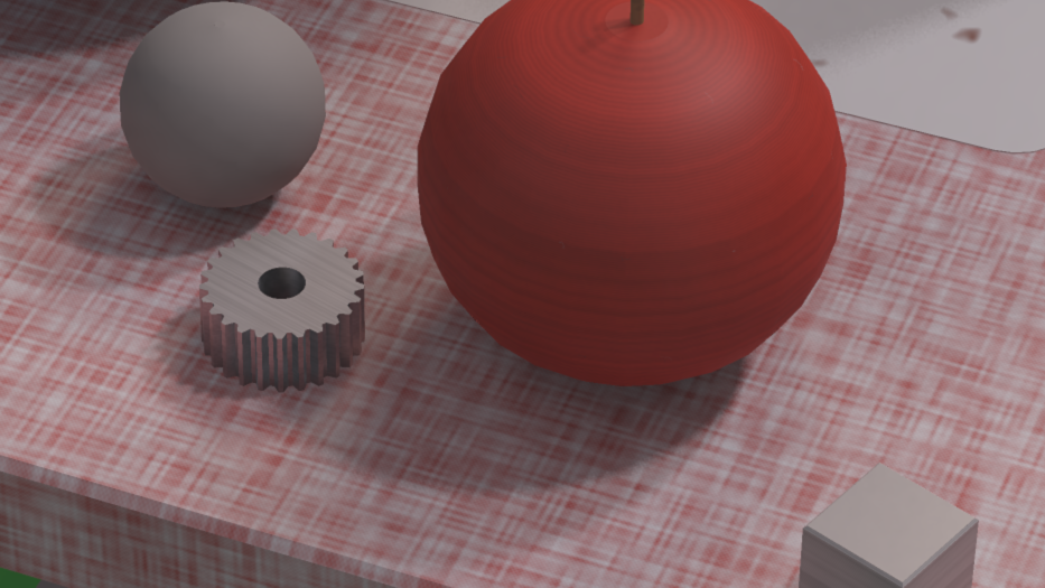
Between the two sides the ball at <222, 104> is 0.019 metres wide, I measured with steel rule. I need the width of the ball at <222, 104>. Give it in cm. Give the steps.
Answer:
Physical size ≈ 1.9 cm (from the question)
No estimate is needed, so the answer is 1.9 cm.
